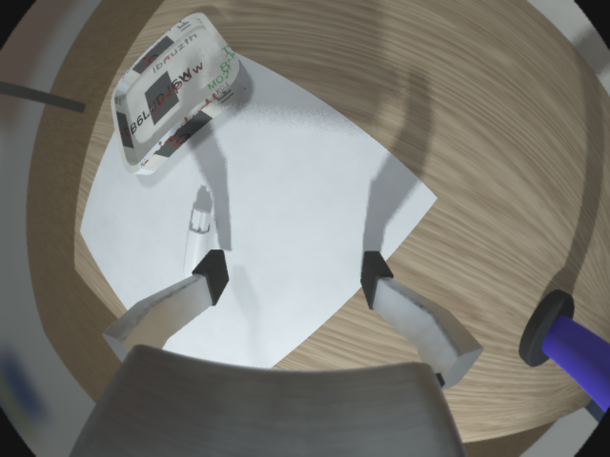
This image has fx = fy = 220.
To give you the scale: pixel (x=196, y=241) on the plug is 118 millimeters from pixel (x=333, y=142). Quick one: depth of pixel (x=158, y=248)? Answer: Approx. 168 millimeters
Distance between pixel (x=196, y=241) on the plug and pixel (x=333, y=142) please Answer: 118 millimeters
